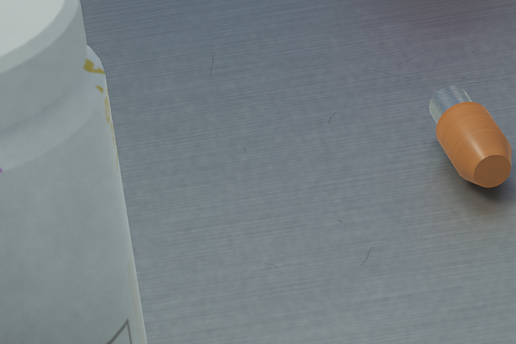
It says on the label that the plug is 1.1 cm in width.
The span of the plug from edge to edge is 1.1 cm.
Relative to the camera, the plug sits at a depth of 37.4 cm.
